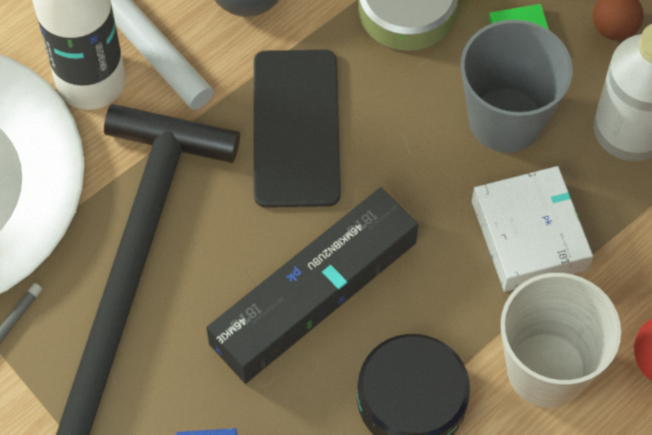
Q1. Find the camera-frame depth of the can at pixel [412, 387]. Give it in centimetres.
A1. Roughly 128 centimetres.

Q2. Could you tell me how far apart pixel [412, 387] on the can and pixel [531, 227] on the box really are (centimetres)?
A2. Roughly 17 centimetres.

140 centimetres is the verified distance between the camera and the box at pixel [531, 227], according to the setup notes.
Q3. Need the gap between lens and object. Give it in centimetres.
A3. 140 centimetres.

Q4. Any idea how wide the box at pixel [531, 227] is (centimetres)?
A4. Roughly 8 centimetres.

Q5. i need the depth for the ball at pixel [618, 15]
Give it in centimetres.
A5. Roughly 148 centimetres.

